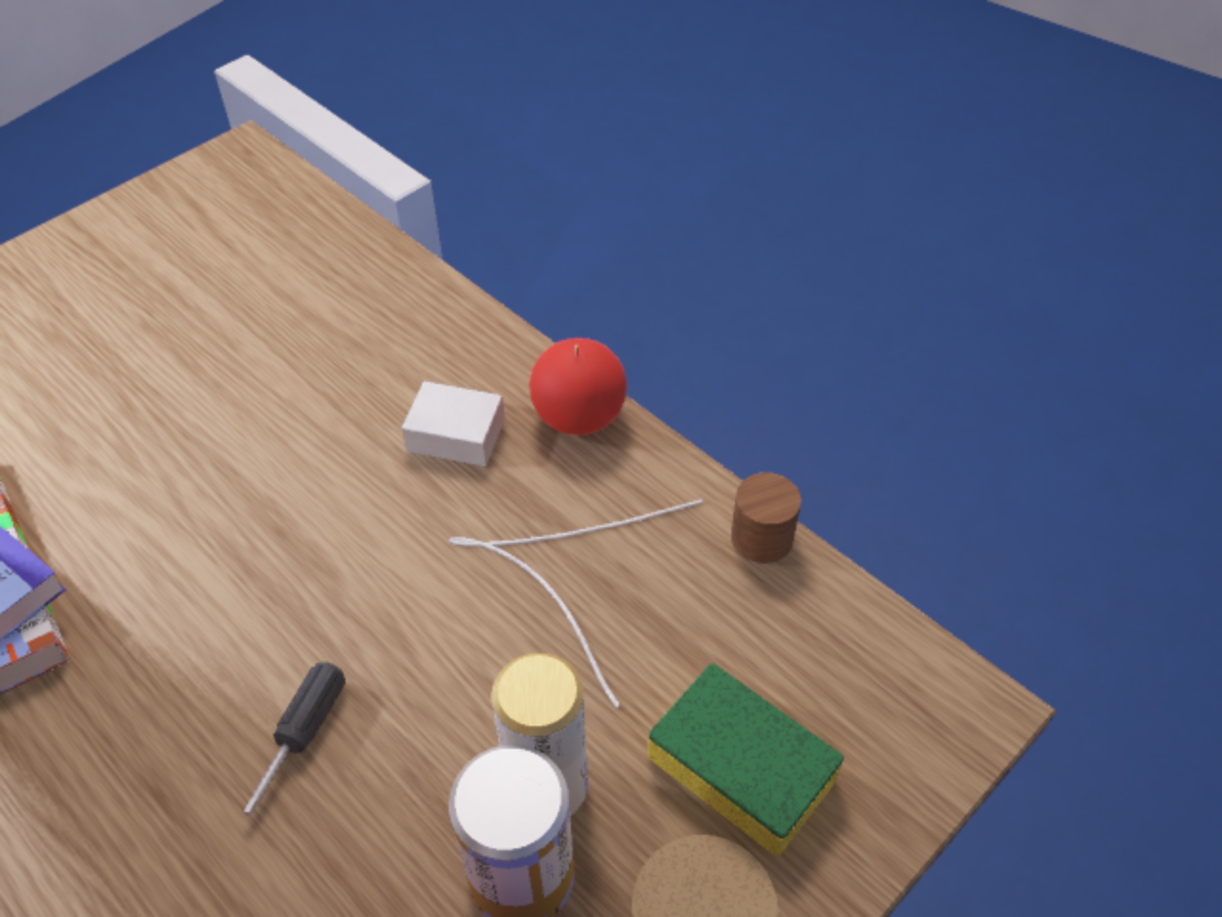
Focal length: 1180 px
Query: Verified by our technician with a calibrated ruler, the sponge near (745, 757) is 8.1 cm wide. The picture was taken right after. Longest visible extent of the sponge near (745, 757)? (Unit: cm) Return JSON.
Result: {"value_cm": 11.6}
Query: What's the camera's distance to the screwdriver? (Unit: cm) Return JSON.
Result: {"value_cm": 83.1}
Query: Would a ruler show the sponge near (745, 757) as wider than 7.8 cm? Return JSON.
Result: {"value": true}
